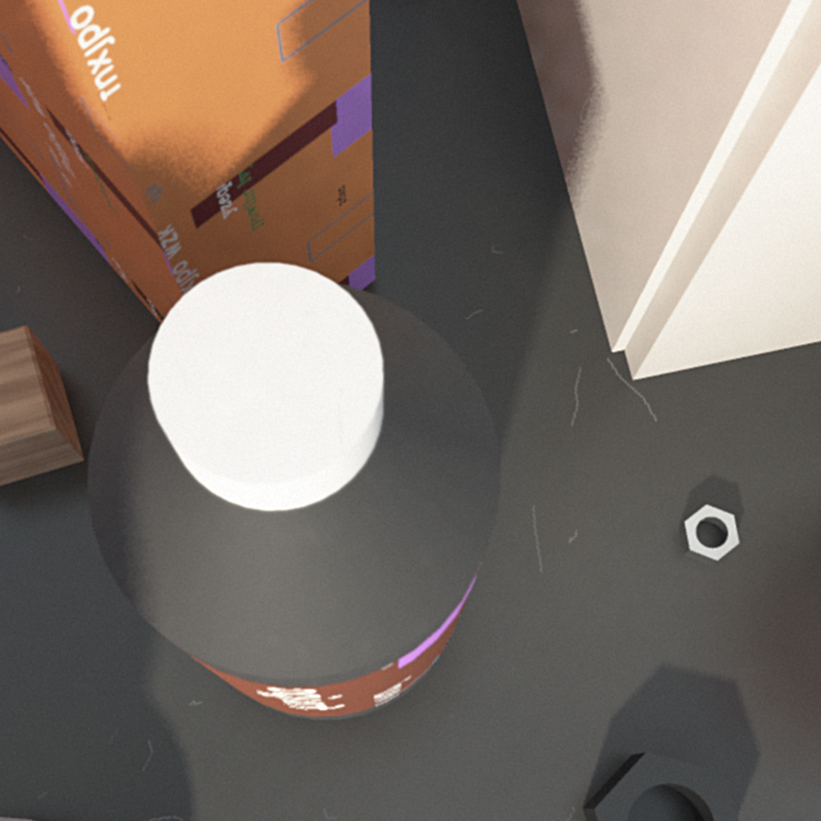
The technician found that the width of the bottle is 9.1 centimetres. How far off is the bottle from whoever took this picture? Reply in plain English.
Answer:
Depth: 20.3 centimetres.
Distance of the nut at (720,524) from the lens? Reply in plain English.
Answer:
That's 39.2 centimetres.
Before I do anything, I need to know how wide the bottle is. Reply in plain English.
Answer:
9.1 centimetres wide.
